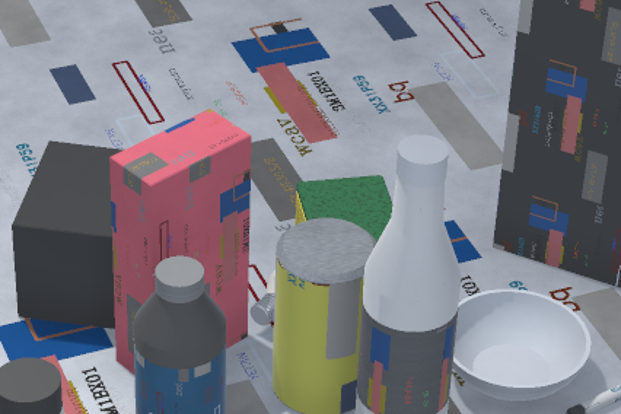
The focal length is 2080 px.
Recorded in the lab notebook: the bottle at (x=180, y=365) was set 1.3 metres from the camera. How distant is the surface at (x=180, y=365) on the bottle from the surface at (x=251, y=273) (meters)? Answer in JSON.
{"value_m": 0.22}

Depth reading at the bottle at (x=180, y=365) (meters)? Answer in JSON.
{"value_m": 1.3}

